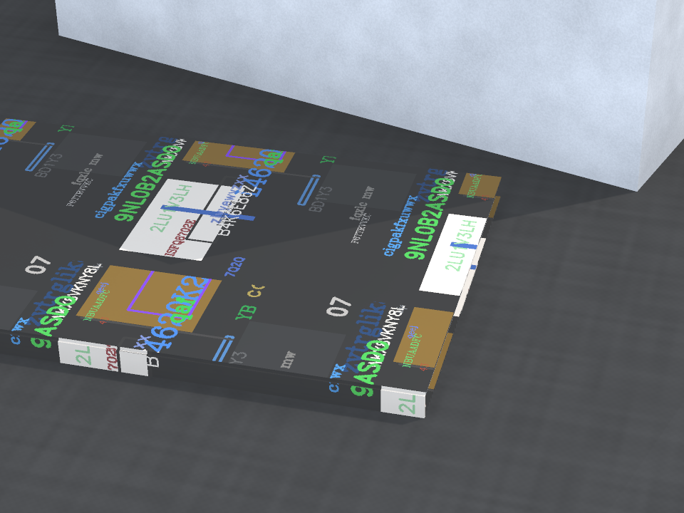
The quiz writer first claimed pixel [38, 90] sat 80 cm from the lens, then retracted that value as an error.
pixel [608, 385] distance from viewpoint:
57 cm
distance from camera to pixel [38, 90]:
76 cm
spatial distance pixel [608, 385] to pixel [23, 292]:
21.1 cm
